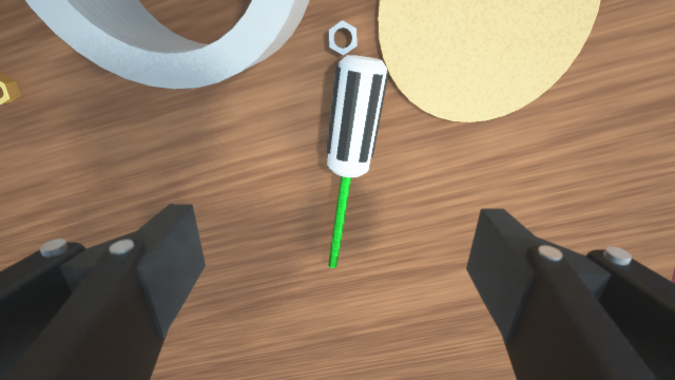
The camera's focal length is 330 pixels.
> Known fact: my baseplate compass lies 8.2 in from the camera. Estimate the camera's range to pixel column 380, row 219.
8.1 in.
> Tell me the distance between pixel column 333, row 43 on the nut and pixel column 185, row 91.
3.2 in.
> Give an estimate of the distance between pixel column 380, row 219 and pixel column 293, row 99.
3.5 in.
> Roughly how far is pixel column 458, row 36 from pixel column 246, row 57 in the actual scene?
3.9 in.
